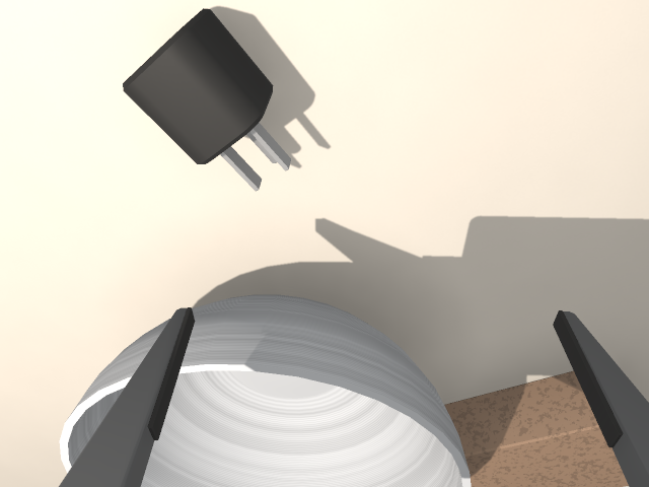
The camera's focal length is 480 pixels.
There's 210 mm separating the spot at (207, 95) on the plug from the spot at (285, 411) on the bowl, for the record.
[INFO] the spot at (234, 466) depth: 288 mm
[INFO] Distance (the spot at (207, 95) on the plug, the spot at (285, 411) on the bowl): 210 mm
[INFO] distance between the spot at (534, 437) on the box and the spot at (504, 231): 116 mm
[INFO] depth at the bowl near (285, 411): 294 mm
